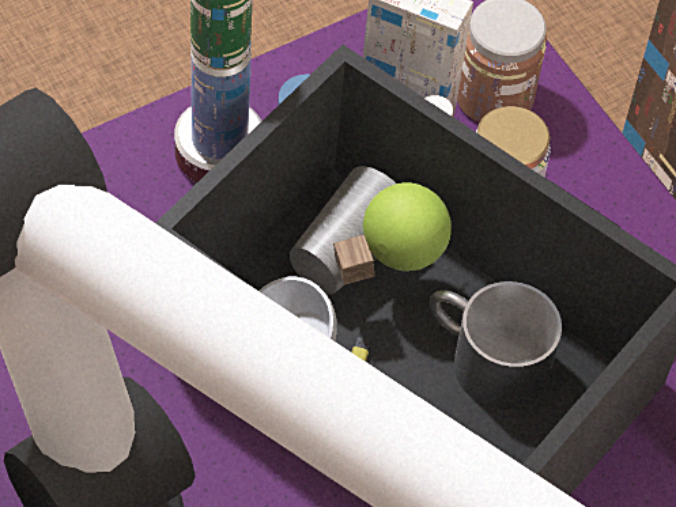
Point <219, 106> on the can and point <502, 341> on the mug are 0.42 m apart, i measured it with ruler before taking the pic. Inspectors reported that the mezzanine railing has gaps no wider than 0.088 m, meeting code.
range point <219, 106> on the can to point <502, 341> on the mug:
0.42 m.
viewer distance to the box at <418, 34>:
2.52 m.
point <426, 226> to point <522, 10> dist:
0.34 m.
